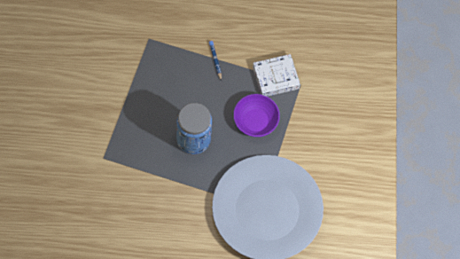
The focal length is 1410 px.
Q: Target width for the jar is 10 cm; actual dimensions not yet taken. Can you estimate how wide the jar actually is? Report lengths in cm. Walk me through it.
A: Distance from the camera ≈ 314.7 cm
Endpoints: (176, 128), (211, 128)
Size in pixels = 211 − 176 = 35 px
True size = distance from the camera × size in pixels ÷ focal length = 314.7 × 35 ÷ 1410 = 7.8 cm
